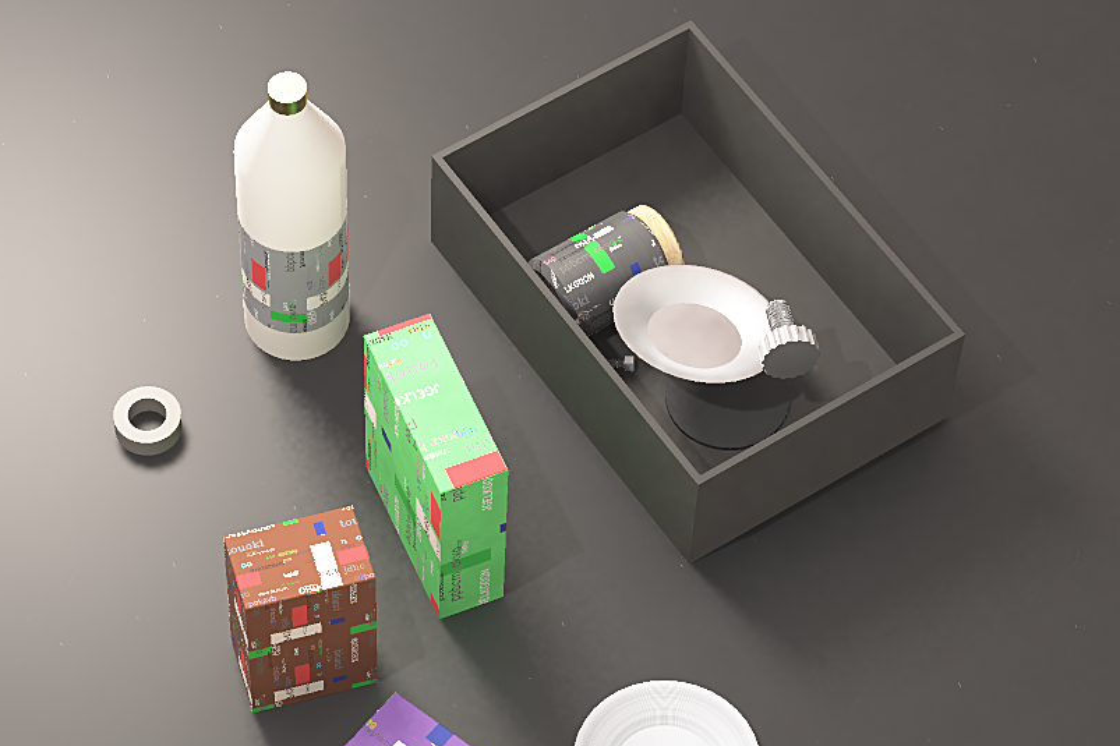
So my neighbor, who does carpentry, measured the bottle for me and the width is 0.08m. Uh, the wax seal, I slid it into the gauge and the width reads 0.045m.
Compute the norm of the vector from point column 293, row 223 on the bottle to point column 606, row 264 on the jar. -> 0.26m.
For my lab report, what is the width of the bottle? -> 0.08m.
